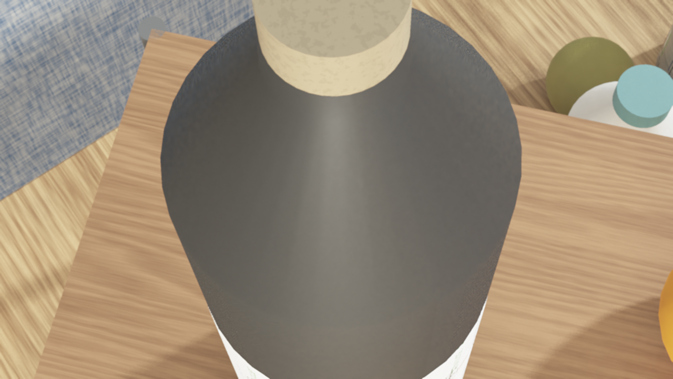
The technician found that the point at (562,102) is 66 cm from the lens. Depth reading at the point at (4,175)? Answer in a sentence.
It's 89 cm away.
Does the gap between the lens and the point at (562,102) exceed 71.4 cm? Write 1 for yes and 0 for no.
0
